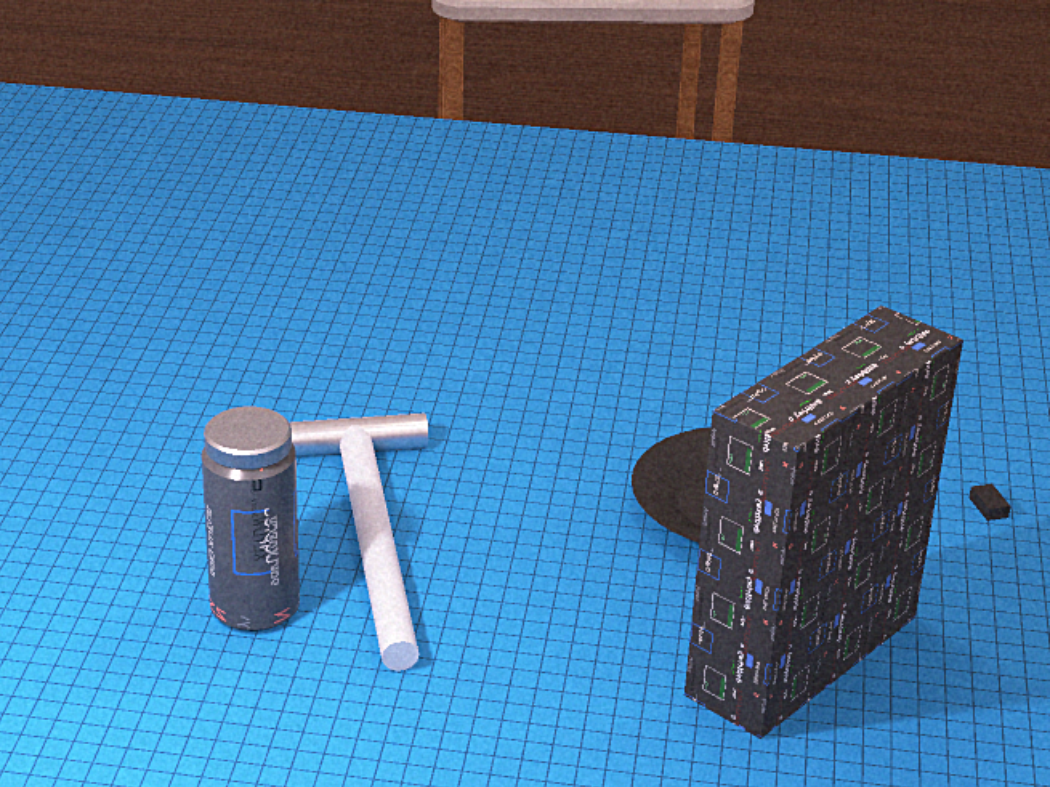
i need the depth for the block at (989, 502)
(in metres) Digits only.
1.6

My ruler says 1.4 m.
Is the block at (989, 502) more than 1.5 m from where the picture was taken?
No.

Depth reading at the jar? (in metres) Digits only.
1.2

